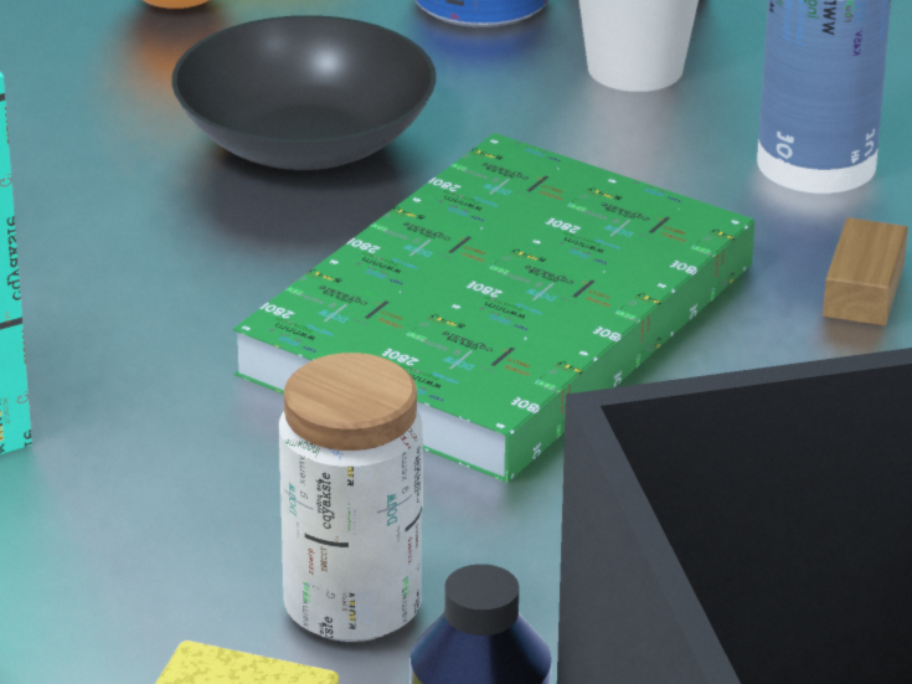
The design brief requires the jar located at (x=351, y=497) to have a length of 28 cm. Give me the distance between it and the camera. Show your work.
Actual span ~ 13.1 cm
Endpoints: (350, 353), (350, 641)
Span in pixels = 641 - 353 = 288 px
Focal length ~ 3200 px
Distance = focal length * actual span / span in pixels = 3200 * 13.1 / 288 = 145.6 cm
